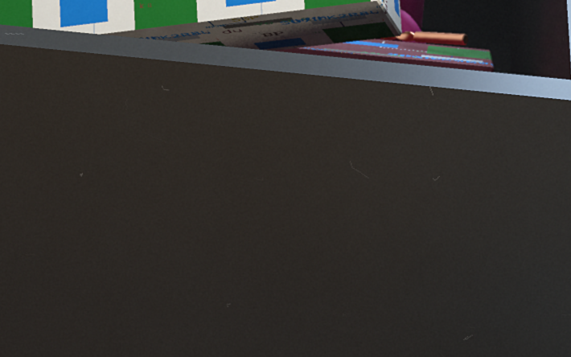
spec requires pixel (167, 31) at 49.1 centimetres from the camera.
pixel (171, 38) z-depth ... 56.9 centimetres.
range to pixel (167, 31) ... 56 centimetres.
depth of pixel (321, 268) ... 45.1 centimetres.
